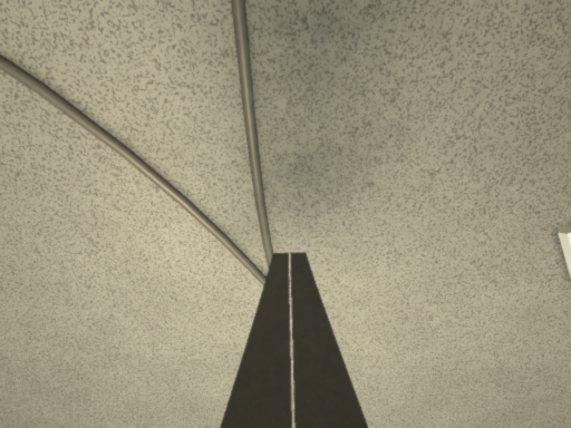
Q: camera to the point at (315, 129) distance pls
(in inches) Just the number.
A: 5.3
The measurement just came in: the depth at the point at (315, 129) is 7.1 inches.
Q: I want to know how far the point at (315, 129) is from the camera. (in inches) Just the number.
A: 7.1
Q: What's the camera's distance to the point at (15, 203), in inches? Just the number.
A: 8.4
